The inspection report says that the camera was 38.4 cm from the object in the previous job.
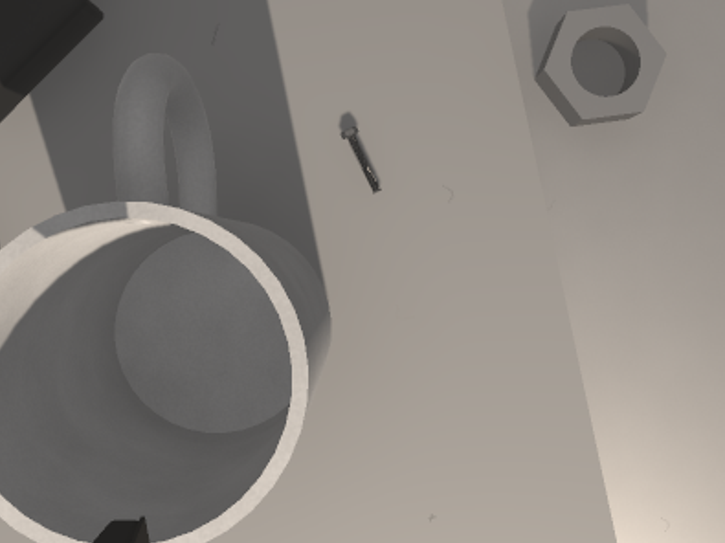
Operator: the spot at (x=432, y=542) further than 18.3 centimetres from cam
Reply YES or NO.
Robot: YES
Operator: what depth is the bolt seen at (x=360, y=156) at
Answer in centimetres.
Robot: Around 28.5 centimetres
